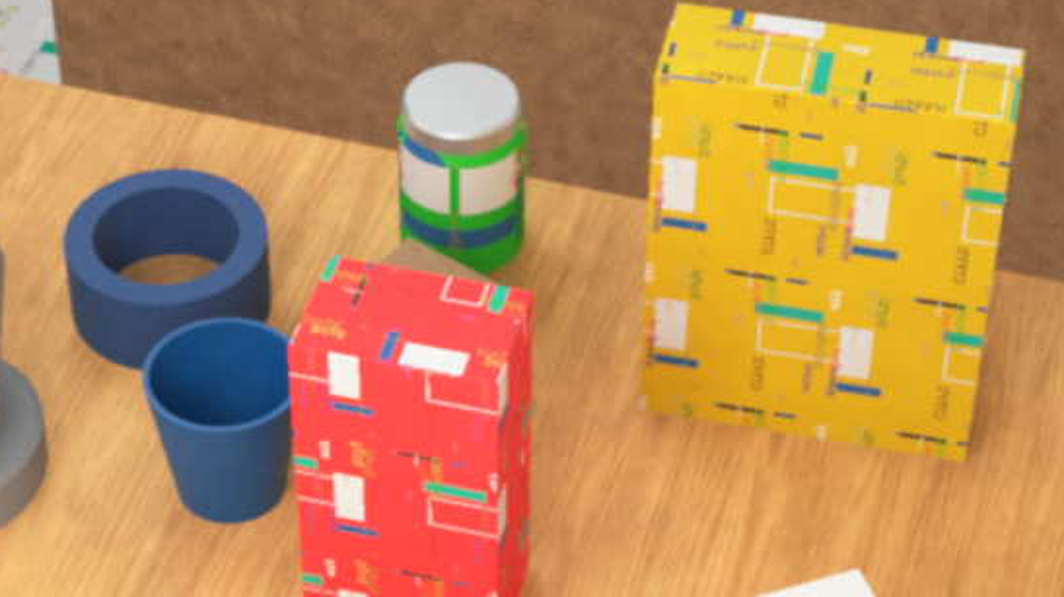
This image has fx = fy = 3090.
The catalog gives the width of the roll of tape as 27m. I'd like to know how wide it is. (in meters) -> I think there's been a mix-up: it looks like 0.11m, not 27m.
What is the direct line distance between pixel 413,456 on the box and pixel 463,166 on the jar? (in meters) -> Around 0.26m
